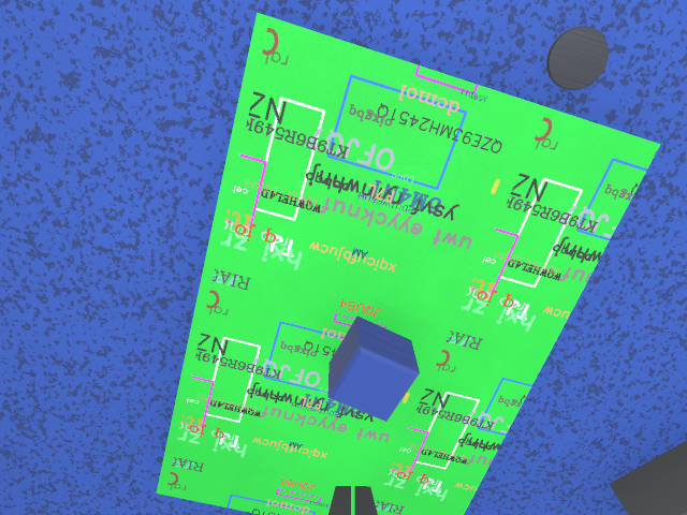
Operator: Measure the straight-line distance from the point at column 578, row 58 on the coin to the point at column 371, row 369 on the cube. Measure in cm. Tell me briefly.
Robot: Somewhere around 12.9 cm.
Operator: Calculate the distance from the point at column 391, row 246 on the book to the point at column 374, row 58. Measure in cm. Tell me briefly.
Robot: Roughly 6.5 cm in a straight line.
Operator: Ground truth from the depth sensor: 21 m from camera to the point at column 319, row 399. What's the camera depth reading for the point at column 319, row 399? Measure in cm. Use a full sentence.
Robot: About 20.9 cm, going by the photo. Is 21 m a typo?
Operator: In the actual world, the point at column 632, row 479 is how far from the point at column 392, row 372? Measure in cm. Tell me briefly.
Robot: About 15.2 cm, straight-line.
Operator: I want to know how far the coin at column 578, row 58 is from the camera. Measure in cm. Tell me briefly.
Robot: I'd estimate 16.9 cm.
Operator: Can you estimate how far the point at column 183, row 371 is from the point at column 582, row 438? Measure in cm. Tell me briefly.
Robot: Close to 18.6 cm.
